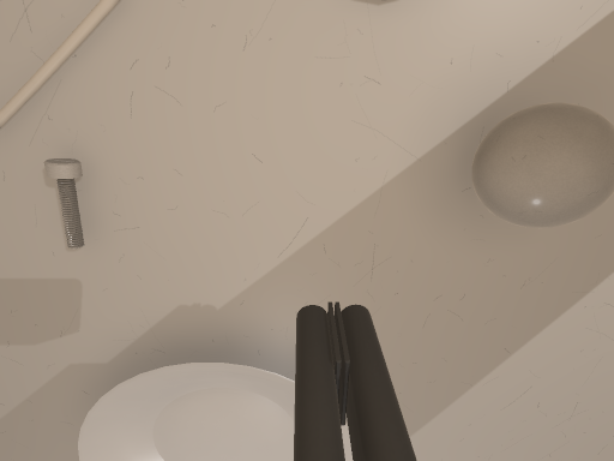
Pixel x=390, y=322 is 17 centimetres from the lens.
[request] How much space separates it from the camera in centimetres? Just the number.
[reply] 17
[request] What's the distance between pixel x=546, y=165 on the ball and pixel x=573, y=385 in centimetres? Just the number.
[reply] 17.1
